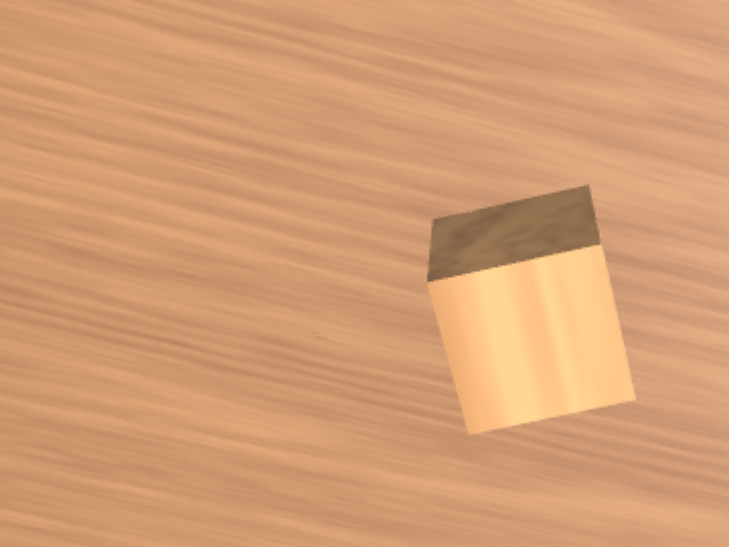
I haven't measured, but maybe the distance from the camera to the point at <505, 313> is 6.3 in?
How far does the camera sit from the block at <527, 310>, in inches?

6.7

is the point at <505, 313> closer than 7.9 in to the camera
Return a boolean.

true

